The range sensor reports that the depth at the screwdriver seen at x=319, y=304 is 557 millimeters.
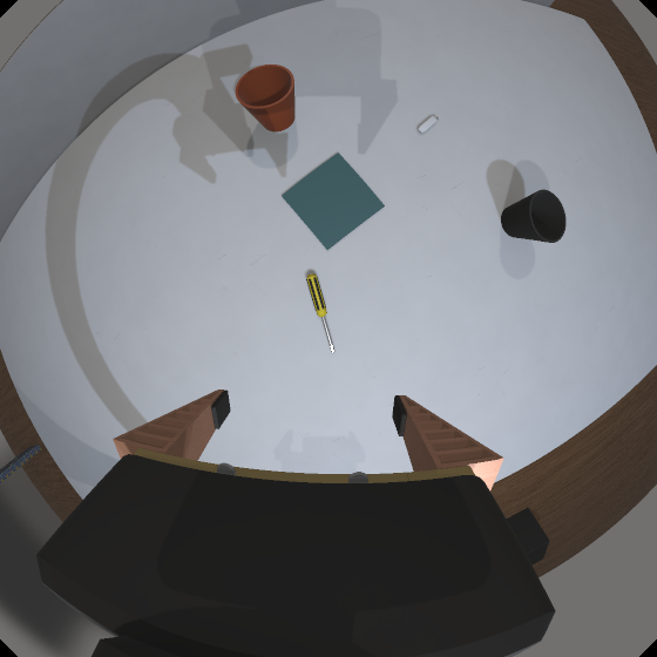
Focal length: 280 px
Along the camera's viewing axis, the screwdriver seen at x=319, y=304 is 557 millimeters out.
